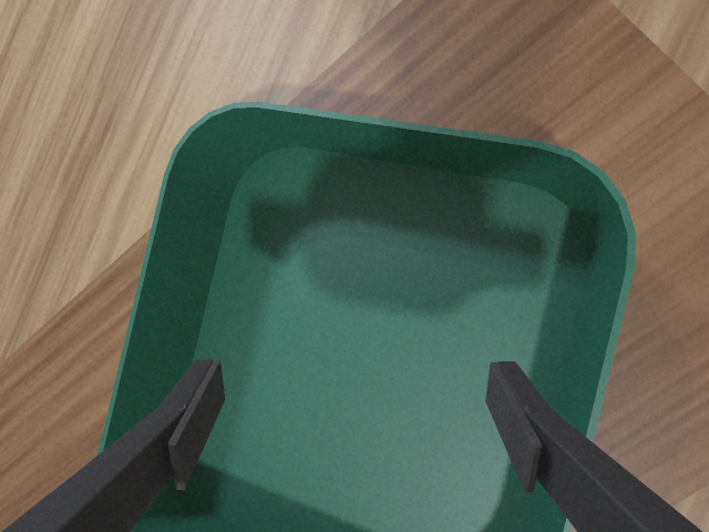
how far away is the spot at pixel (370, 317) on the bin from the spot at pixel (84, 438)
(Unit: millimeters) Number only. 184
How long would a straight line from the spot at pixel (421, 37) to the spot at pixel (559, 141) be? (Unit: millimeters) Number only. 83
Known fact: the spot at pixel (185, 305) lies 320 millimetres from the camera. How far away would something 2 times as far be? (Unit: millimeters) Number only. 640
